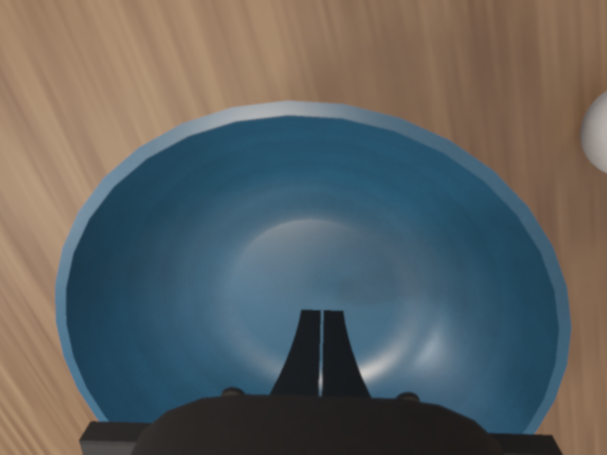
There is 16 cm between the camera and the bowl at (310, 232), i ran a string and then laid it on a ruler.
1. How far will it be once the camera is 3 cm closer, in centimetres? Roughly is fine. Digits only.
13
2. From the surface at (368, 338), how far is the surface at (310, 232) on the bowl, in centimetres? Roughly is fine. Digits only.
5
